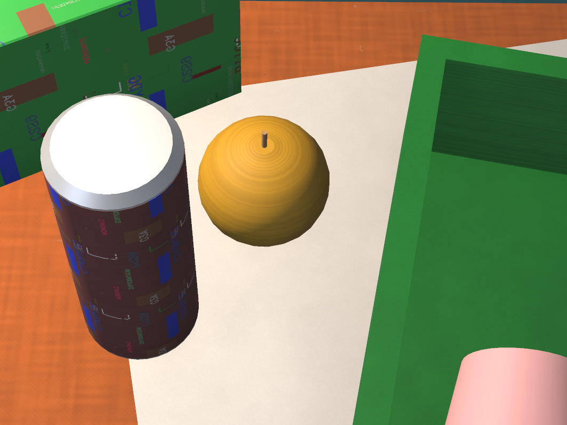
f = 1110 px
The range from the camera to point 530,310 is 52 centimeters.
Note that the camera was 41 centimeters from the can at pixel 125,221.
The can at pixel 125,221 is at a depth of 41 centimeters.
